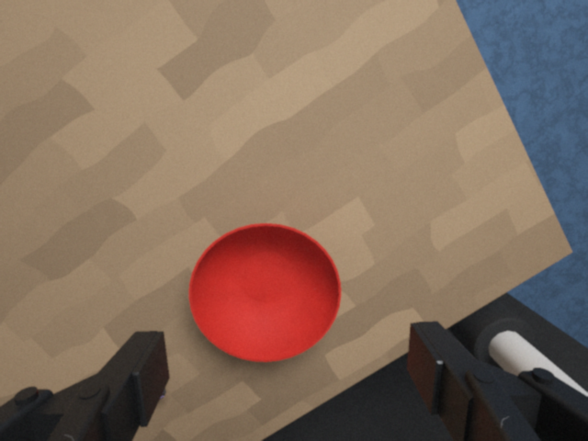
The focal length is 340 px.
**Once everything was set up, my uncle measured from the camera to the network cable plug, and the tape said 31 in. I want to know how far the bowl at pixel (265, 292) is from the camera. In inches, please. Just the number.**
18.1

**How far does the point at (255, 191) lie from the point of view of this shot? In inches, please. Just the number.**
16.9

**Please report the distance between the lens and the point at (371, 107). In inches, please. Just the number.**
16.2

